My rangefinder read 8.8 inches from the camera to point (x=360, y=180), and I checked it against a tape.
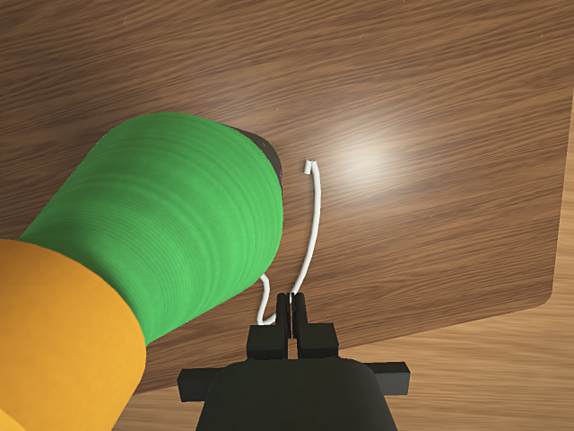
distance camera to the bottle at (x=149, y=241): 1.6 inches.
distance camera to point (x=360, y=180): 8.8 inches.
